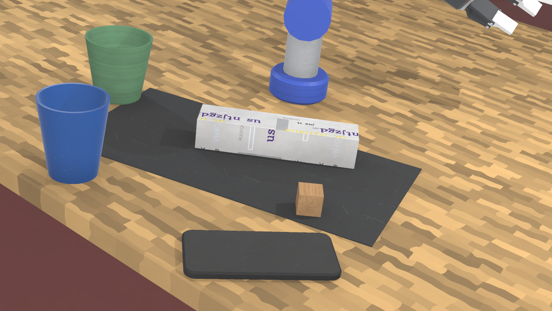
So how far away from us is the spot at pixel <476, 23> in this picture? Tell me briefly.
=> 160.2 cm, roughly.
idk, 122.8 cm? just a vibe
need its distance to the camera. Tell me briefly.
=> Somewhere near 160.2 cm.
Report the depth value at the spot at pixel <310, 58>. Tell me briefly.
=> Approximately 114.3 cm.
